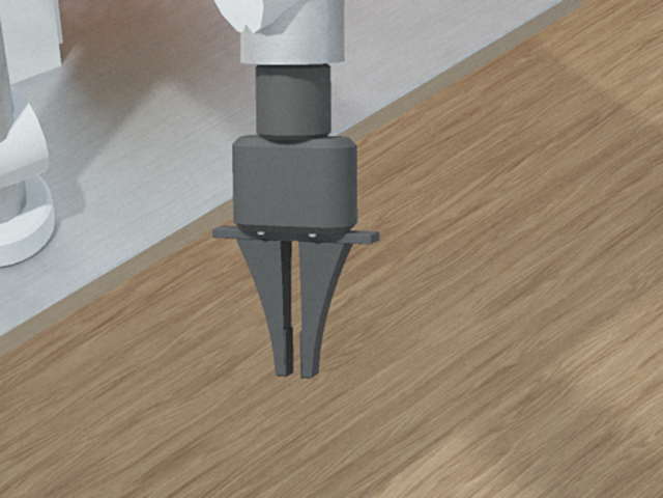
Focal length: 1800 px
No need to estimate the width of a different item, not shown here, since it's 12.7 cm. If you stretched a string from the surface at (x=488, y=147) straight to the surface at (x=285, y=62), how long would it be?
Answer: 186 cm
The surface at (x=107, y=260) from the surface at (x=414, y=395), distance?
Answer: 97.4 cm
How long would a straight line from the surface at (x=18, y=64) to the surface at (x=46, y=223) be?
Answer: 23.1 cm
